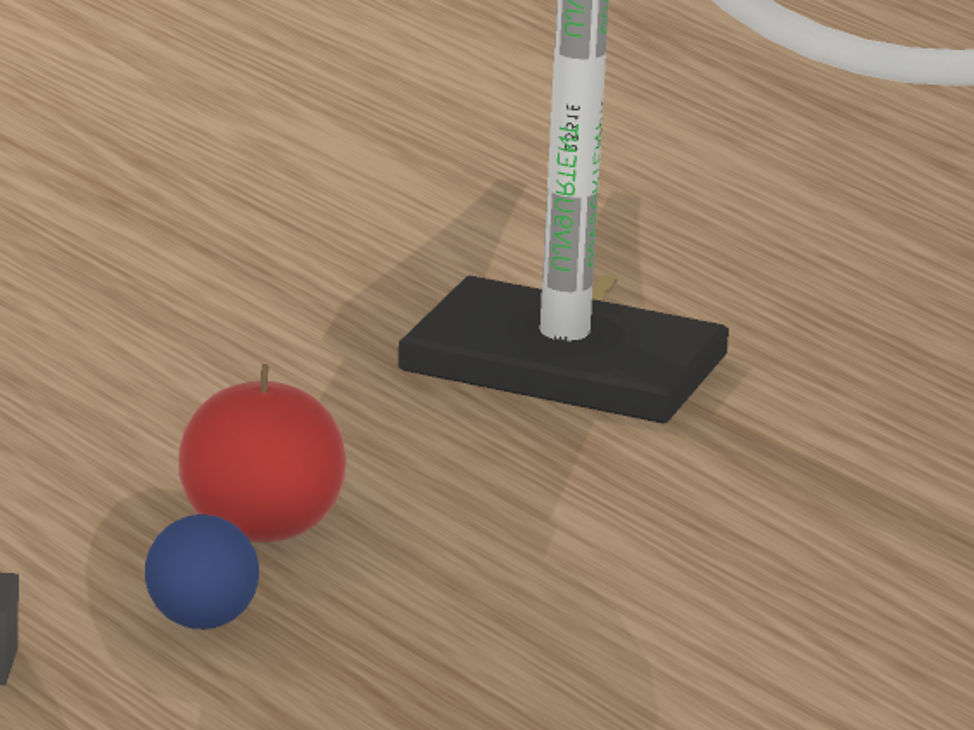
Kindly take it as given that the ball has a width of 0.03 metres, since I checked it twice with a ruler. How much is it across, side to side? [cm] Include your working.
Real size = 3.0 cm (as stated)
So the width is 3.0 cm.
